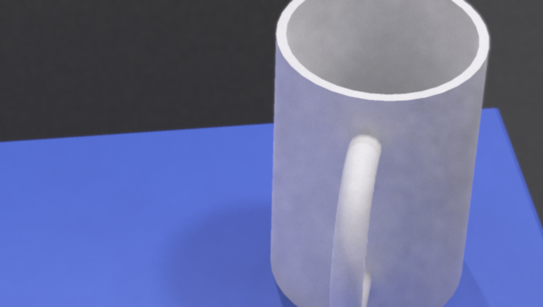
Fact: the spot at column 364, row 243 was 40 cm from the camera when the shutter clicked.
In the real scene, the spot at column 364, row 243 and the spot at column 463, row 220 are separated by 5 cm, point to point.
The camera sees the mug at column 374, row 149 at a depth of 41 cm.
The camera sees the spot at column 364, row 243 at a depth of 40 cm.
